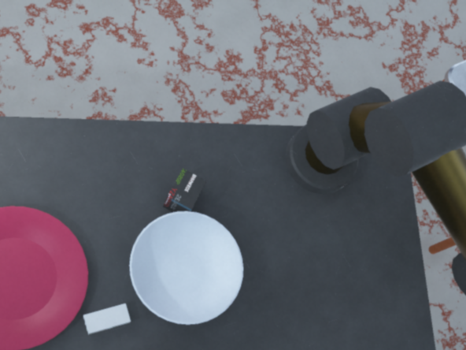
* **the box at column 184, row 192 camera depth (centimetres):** 110.9
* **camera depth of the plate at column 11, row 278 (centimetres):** 107.1
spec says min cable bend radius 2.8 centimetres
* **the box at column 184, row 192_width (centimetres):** 4.8
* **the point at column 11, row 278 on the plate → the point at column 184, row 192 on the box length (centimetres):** 32.9
